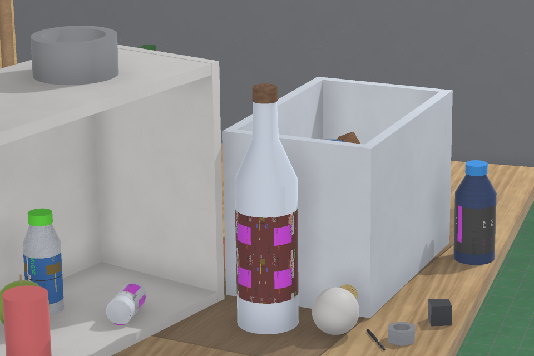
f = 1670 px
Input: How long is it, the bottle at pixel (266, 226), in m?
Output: 0.31 m
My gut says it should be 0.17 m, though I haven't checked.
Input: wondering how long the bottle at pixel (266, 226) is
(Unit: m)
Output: 0.31 m
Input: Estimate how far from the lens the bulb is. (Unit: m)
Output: 2 m
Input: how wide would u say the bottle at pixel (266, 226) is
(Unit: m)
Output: 0.07 m
